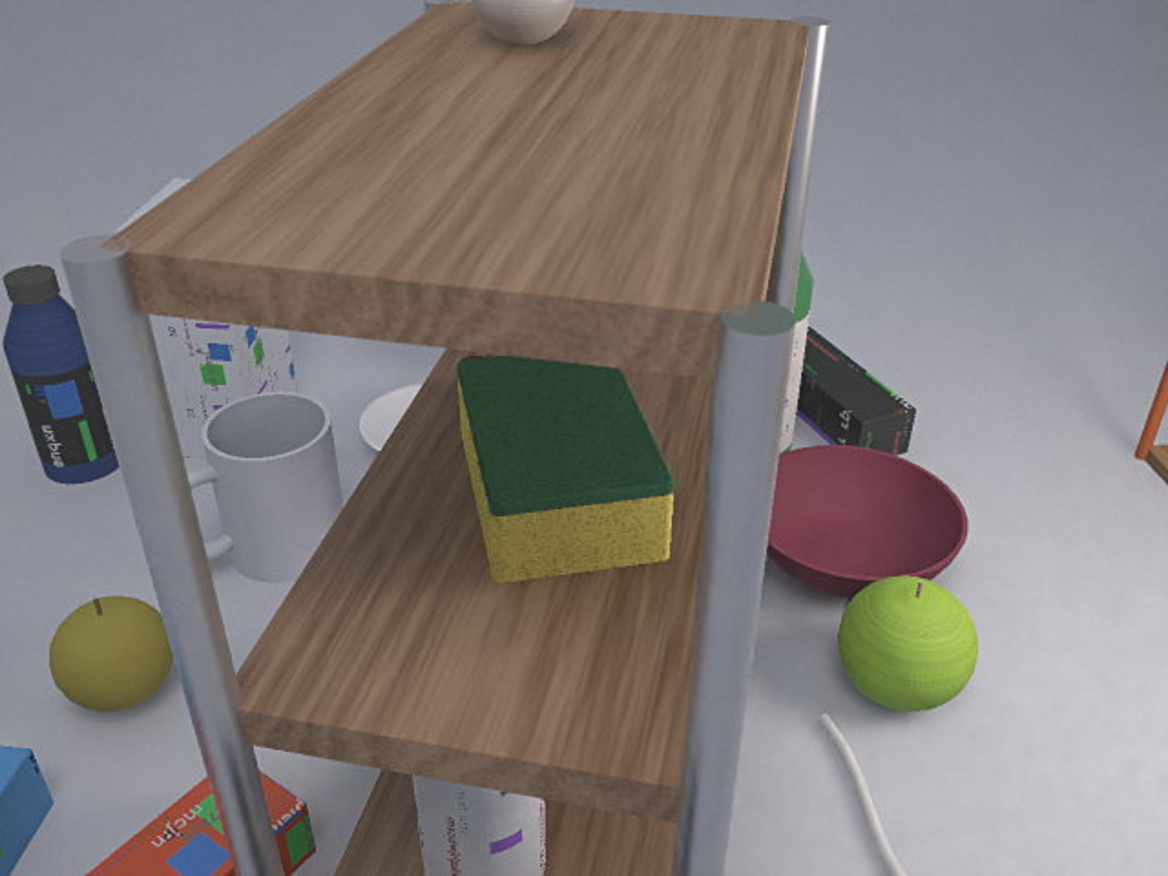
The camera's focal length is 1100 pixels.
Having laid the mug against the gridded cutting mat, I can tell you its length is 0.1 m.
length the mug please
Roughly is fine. 0.1 m
